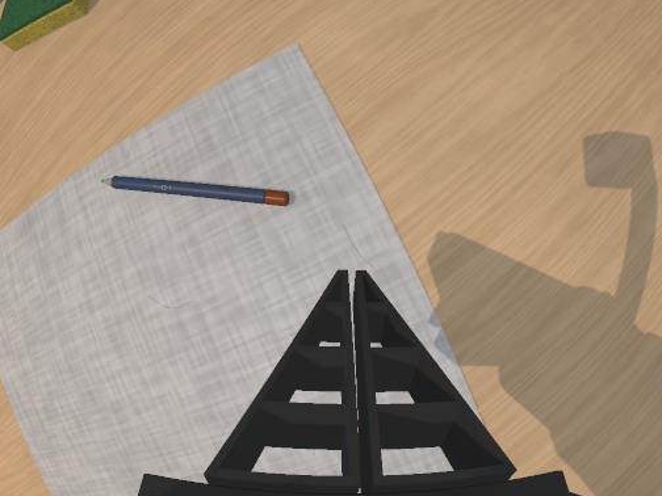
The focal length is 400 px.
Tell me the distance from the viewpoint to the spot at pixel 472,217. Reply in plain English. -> Depth: 19.5 cm.
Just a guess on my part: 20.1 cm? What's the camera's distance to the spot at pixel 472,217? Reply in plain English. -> Its depth is about 19.5 cm.
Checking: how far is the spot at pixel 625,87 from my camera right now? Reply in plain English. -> Maybe 18.7 cm.
